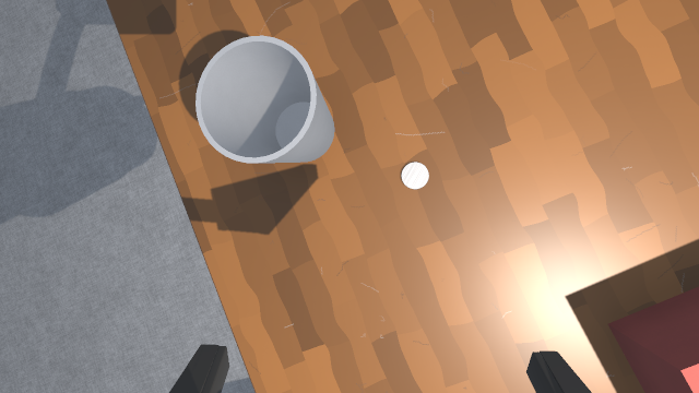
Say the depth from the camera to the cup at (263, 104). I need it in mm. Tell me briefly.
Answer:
Estimated at 269 millimetres.
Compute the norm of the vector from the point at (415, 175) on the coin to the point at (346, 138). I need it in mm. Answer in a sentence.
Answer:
I'd say 57 millimetres.
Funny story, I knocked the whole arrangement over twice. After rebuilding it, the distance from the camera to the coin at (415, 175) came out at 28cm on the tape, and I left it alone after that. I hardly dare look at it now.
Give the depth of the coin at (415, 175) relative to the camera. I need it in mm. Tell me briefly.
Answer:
280 millimetres from the camera.
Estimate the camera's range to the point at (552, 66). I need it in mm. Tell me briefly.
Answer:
Depth: 267 millimetres.
